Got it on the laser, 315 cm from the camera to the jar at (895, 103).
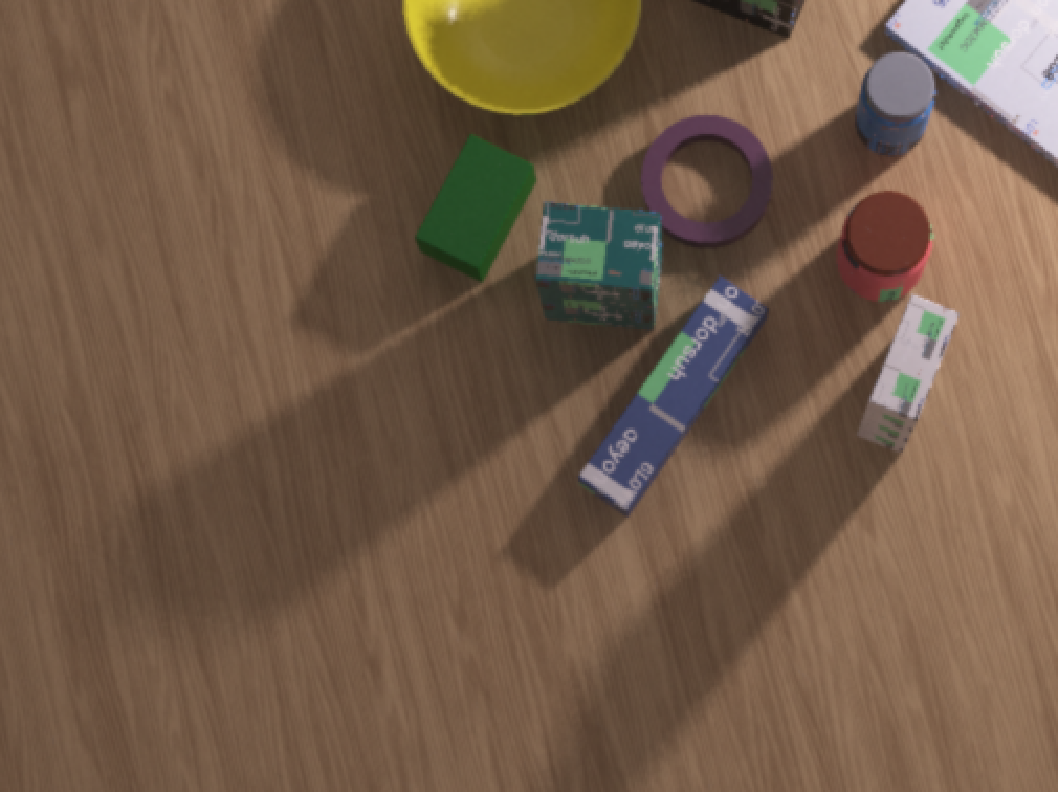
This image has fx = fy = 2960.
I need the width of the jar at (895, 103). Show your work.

Distance from the camera ≈ 315.0 cm (your figure)
Edge pixels: (859, 93), (929, 114)
Size in the image = √((929 - 859)² + (114 - 93)²) = 73 px
True size = distance from the camera × size in the image / focal length = 315.0 × 73 / 2960 = 7.8 cm
